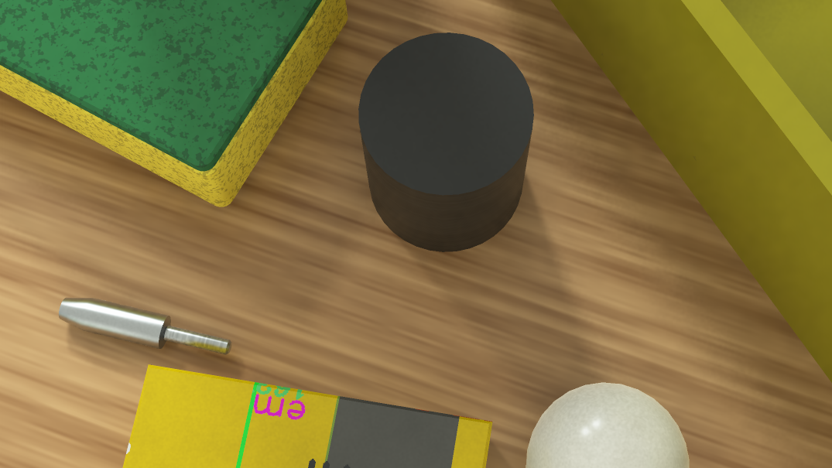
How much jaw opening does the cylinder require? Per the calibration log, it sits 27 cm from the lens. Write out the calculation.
Distance ≈ 27.0 cm, as given
Endpoints: (359, 127), (527, 155)
Size in pixels = sqrt((527 - 359)^2 + (155 - 127)^2) = 170 px
Focal length ≈ 1340 px
Physical size = distance * size in pixels / focal length = 27.0 * 170 / 1340 = 3.4 cm
